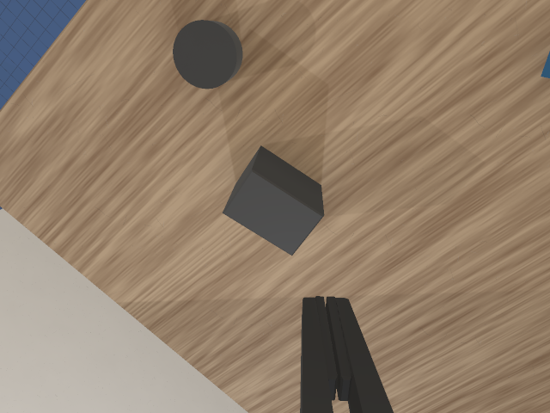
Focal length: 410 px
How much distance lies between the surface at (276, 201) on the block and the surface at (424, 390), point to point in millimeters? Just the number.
315
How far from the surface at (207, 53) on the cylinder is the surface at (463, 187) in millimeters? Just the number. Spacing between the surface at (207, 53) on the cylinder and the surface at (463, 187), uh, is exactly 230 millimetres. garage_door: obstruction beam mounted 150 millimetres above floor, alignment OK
230
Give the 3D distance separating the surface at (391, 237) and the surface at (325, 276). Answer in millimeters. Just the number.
71
